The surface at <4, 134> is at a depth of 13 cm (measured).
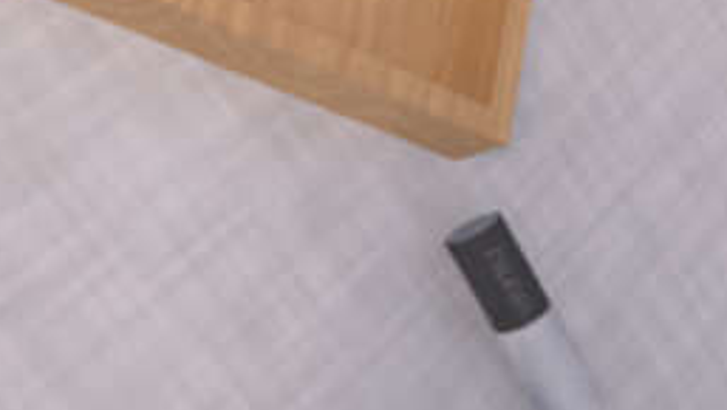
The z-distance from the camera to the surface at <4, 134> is 13 cm.
